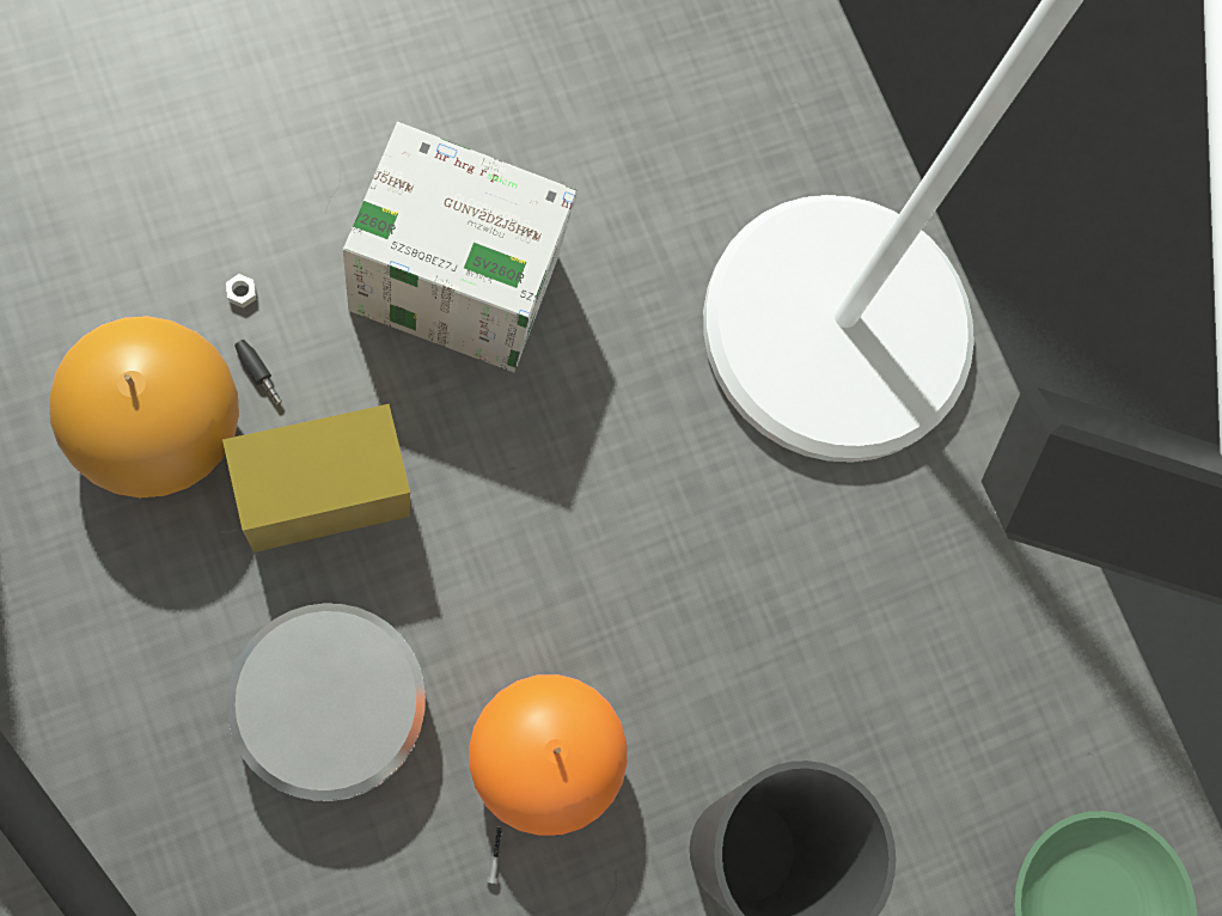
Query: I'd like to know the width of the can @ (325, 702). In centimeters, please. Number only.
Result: 8.4
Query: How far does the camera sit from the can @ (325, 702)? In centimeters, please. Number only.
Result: 63.7
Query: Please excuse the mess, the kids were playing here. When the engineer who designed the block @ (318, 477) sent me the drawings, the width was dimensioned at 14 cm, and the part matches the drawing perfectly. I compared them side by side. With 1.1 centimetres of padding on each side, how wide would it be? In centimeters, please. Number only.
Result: 16.2
